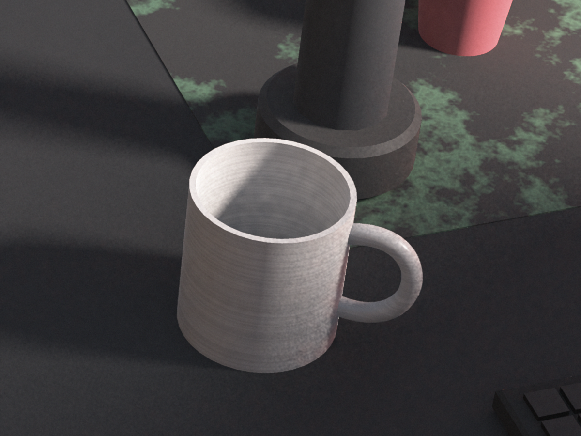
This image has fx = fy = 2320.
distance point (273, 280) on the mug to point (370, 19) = 16 centimetres
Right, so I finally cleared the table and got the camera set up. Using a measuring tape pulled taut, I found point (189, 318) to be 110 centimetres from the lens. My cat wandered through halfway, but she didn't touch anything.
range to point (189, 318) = 110 centimetres
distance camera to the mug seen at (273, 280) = 106 centimetres
